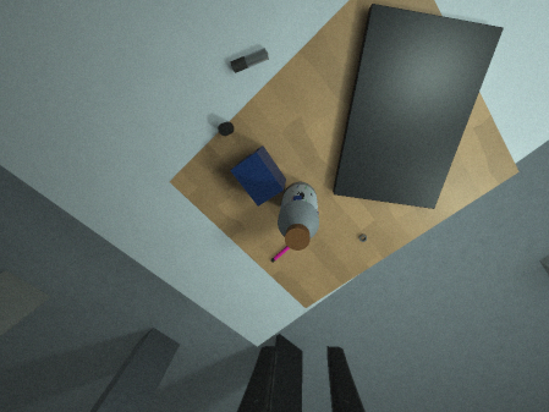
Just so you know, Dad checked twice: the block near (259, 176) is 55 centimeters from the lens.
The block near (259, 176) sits 55 centimeters from the camera.
